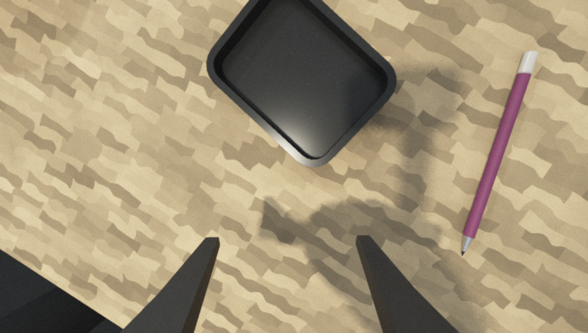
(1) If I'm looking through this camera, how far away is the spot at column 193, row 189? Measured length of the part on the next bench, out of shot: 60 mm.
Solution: 191 mm
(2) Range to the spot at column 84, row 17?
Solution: 186 mm
